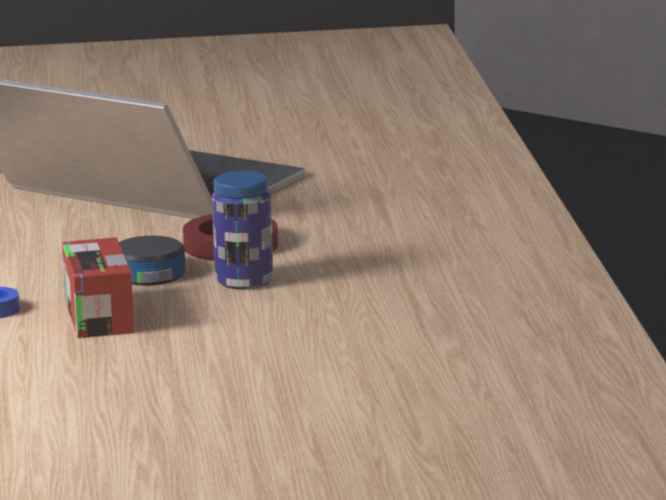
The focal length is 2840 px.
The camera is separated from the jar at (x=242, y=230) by 3.2 metres.
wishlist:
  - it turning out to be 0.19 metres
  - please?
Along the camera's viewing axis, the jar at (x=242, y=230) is 3.2 metres out.
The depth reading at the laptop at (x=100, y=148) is 3.45 metres.
